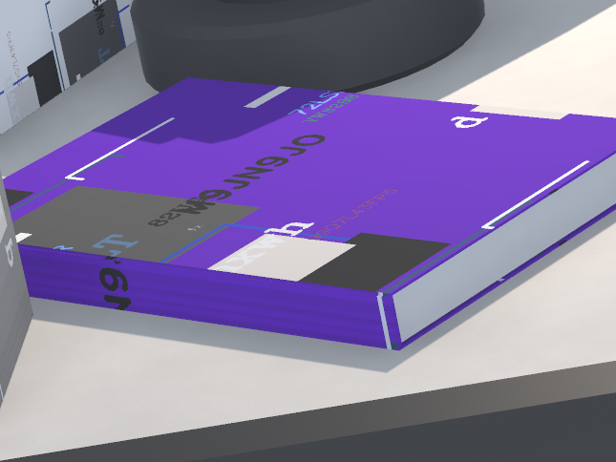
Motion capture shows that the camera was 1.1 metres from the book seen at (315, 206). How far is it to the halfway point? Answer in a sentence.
Going by the figure you gave, it's 0.55 metres.
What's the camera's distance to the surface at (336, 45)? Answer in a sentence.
The surface at (336, 45) has a depth from the camera of 1.22 metres.
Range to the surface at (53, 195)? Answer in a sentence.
The surface at (53, 195) is at a depth of 1.15 metres.
